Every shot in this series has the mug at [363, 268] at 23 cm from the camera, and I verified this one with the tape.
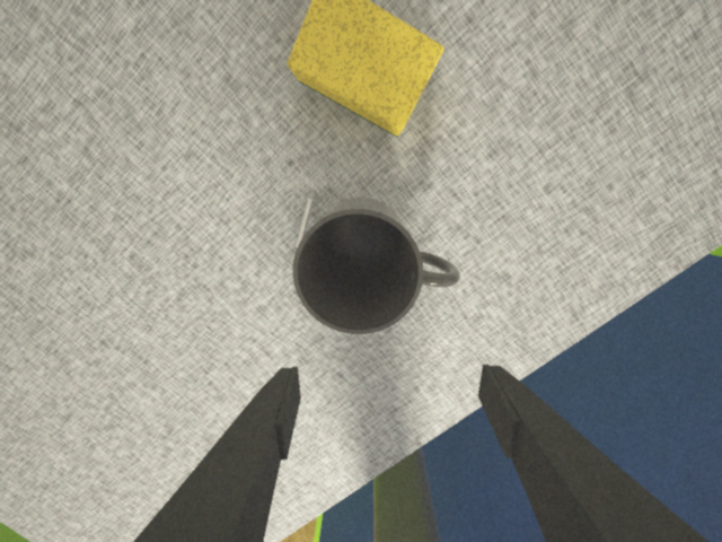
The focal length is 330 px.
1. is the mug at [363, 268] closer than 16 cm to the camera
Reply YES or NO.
NO
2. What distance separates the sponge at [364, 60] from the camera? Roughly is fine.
17 cm from the camera.
